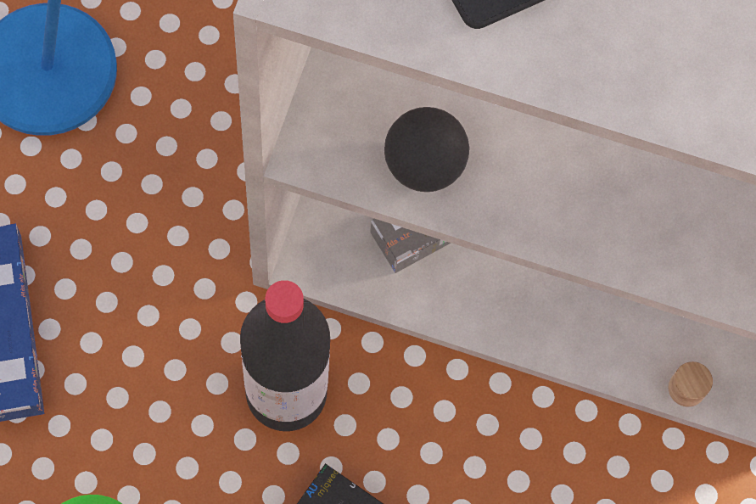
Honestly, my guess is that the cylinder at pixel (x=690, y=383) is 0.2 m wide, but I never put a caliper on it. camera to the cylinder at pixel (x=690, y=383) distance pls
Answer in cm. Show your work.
True size ≈ 4.2 cm
Edge pixels: (675, 401), (705, 367)
Size in pixels = sqrt((705 - 675)^2 + (401 - 367)^2) = 45 px
Focal length ≈ 1880 px
Depth = focal length * true size / size in pixels = 1880 * 4.2 / 45 = 175.5 cm
